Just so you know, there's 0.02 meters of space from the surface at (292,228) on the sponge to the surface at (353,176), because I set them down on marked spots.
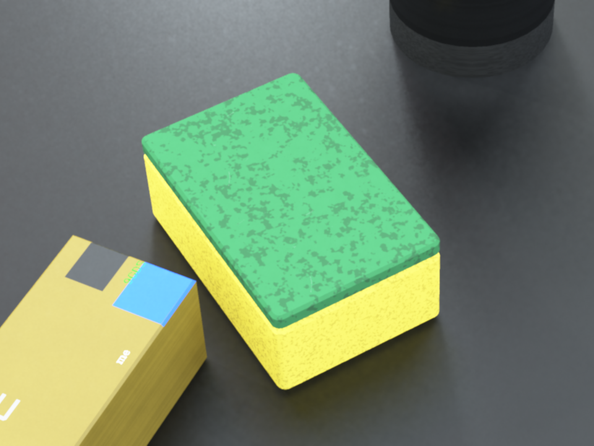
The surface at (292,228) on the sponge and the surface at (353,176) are 0.02 meters apart.
